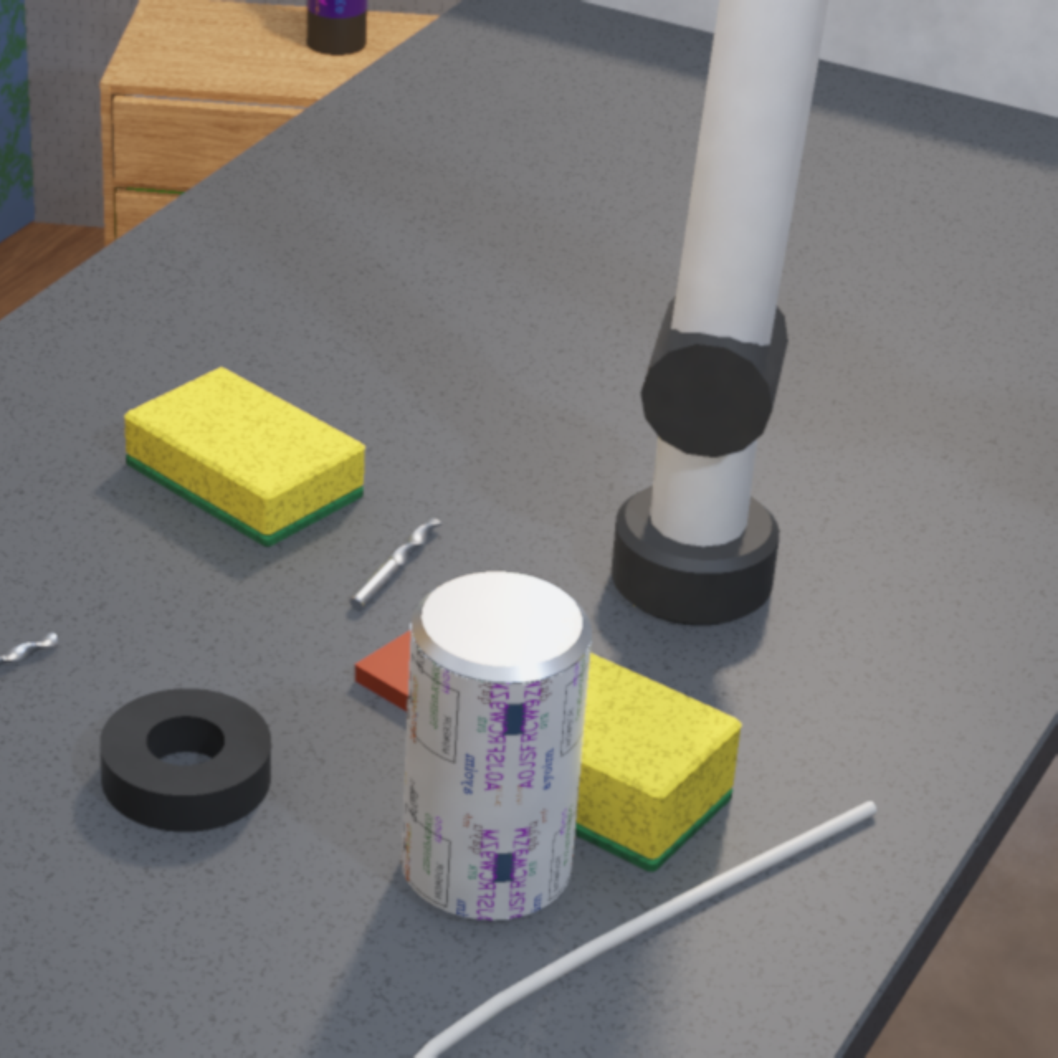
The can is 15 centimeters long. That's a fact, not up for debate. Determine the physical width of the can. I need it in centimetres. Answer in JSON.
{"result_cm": 7}
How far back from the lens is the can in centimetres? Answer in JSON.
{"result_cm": 113}
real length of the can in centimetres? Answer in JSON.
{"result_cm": 15}
